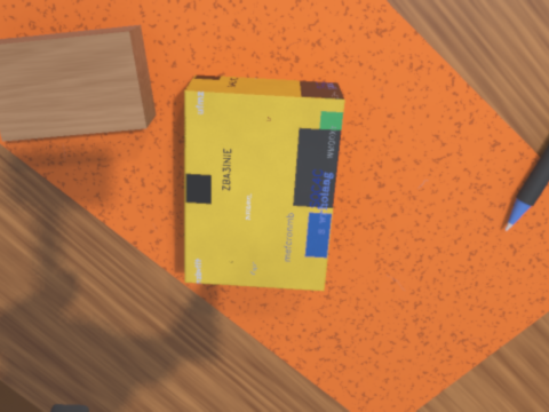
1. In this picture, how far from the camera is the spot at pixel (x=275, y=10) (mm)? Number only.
351
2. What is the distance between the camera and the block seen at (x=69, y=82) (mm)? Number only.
339
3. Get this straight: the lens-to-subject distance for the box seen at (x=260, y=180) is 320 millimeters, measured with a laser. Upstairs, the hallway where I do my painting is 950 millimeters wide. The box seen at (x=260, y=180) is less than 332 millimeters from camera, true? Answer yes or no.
Yes.
